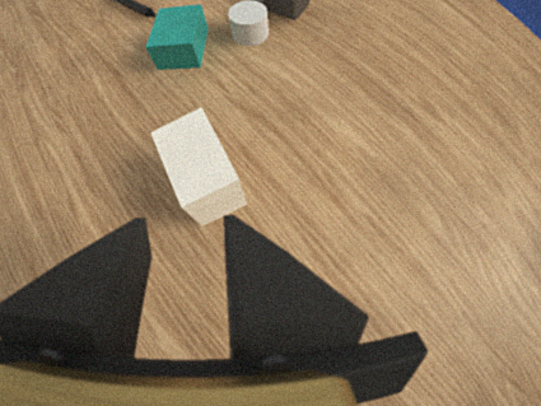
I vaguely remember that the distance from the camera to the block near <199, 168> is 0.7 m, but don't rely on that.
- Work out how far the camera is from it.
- 0.177 m
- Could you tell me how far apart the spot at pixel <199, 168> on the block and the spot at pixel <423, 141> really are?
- 0.181 m
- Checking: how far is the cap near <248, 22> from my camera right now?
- 0.24 m
